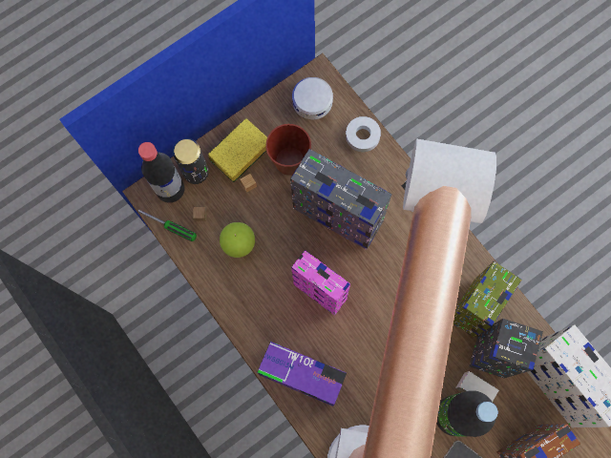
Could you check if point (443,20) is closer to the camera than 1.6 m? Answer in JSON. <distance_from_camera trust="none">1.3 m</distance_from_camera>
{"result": false}
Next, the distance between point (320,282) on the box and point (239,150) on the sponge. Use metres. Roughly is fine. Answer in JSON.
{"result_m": 0.4}
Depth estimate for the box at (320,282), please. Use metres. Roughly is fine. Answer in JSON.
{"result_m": 1.4}
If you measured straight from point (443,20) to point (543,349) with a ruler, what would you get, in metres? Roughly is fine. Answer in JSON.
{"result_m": 1.5}
